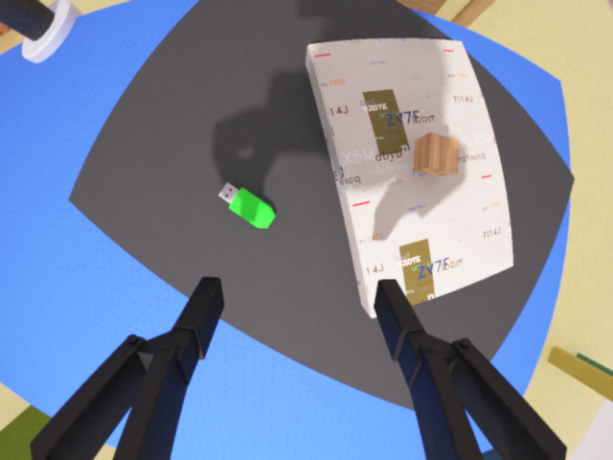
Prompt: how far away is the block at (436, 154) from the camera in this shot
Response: 0.156 m

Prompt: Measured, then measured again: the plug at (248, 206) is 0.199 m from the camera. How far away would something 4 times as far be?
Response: 0.796 m

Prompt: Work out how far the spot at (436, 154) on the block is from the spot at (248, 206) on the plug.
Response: 0.138 m

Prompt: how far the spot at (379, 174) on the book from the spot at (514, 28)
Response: 2.165 m

